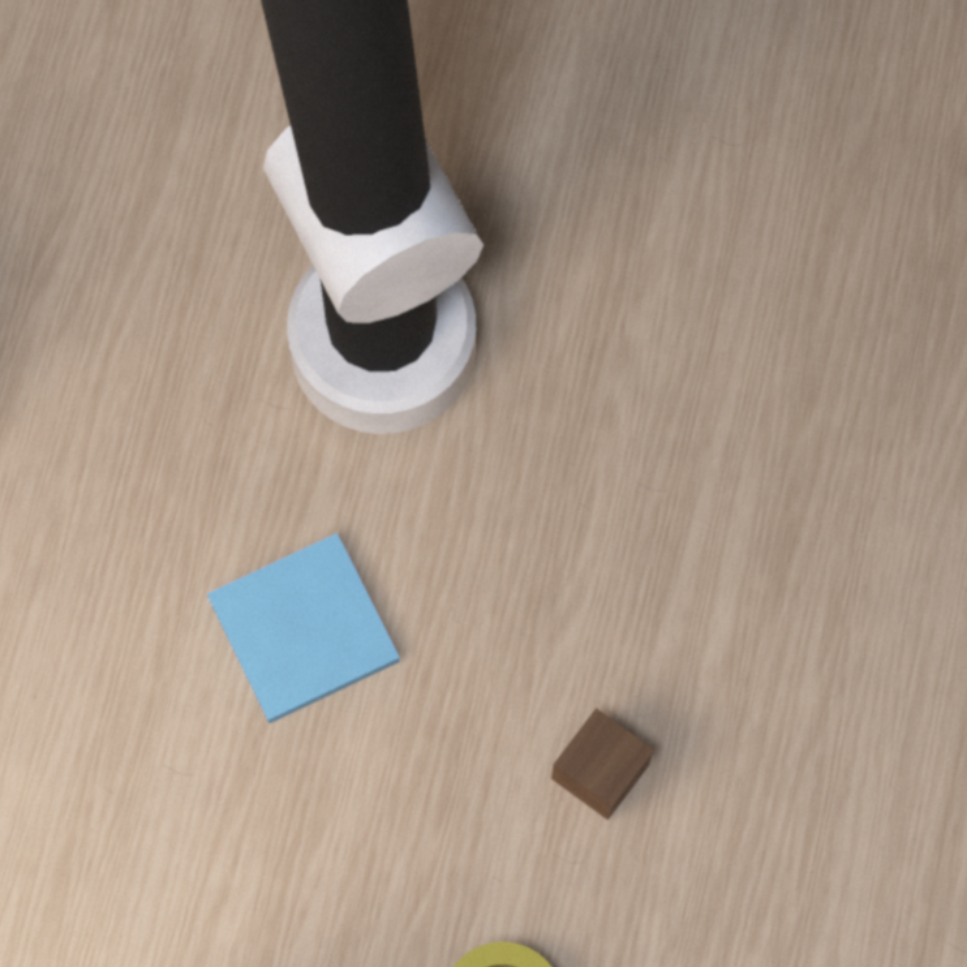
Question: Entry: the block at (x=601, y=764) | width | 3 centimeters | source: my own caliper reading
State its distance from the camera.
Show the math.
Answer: True size = 3.0 cm (given)
Opposite edges: (570, 740), (632, 786)
Size in the image = √((632 - 570)² + (786 - 740)²) = 77 px
Focal length ≈ 2770 px
Distance = focal length × true size / size in the image = 2770 × 3.0 / 77 = 107.9 cm
